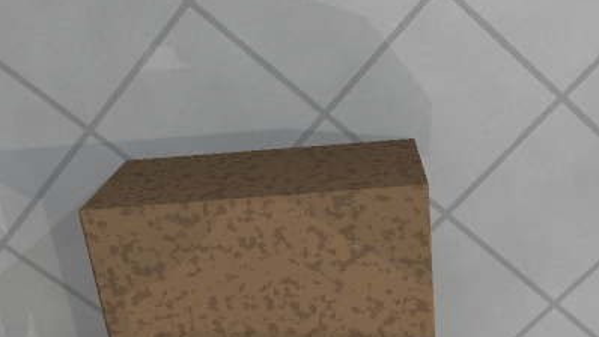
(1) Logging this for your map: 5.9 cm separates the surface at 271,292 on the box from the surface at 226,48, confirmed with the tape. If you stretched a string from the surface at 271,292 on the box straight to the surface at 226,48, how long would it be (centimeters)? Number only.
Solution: 5.9
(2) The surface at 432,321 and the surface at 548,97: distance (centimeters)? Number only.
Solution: 6.2
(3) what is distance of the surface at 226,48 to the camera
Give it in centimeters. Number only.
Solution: 16.1
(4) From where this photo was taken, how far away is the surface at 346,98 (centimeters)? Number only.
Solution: 16.3
